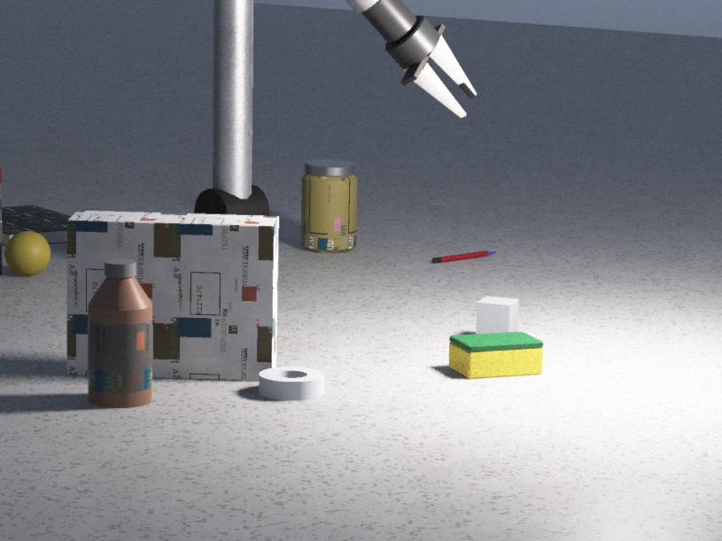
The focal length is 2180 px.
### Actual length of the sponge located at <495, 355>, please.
0.1 meters

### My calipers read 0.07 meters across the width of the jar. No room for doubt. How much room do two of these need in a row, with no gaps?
0.14 meters

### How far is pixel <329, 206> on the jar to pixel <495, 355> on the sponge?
0.69 meters

